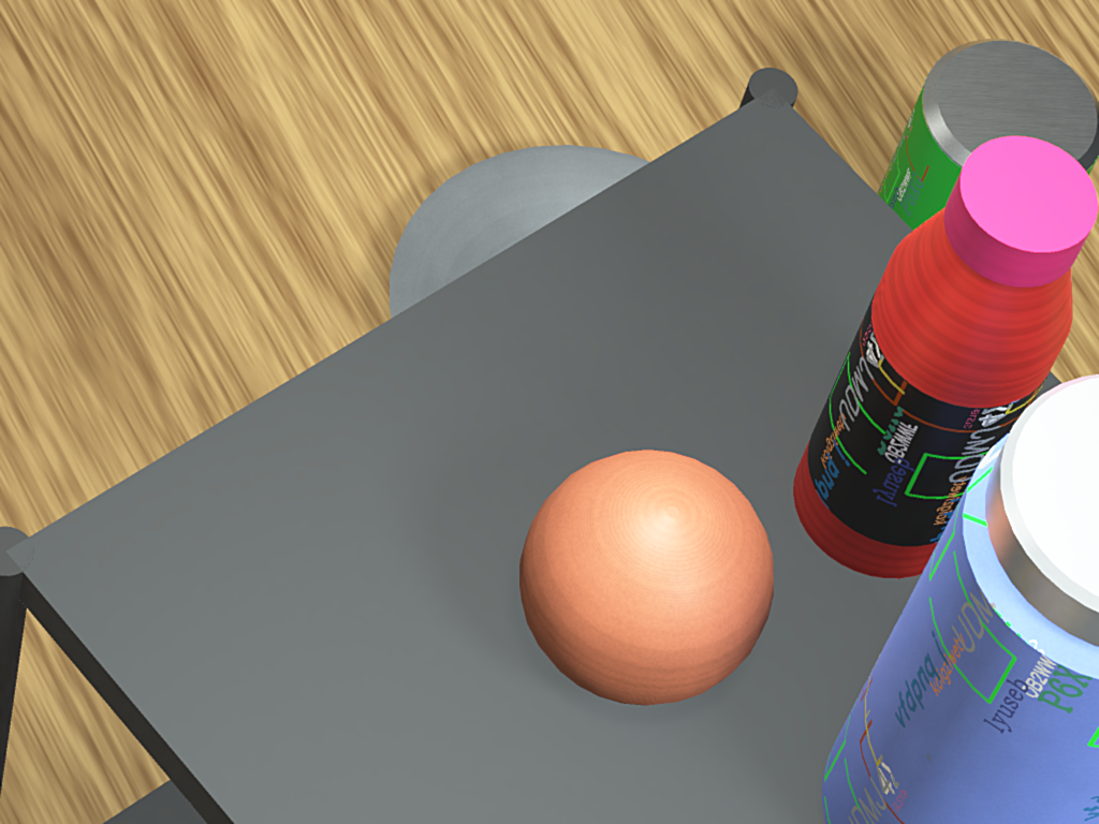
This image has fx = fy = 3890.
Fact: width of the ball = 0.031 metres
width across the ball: 0.031 metres
